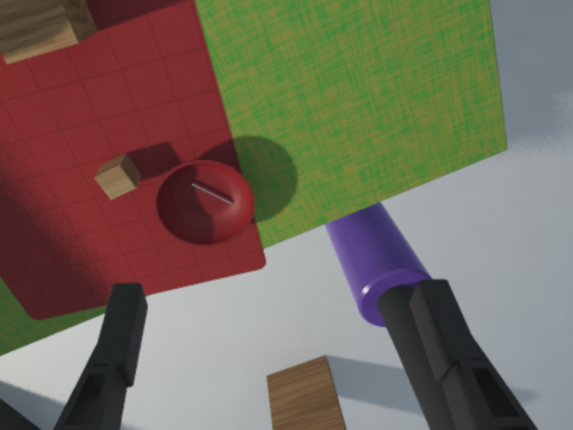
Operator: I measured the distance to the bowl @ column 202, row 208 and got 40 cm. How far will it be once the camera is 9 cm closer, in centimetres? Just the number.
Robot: 31
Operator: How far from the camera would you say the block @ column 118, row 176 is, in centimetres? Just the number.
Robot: 34.6
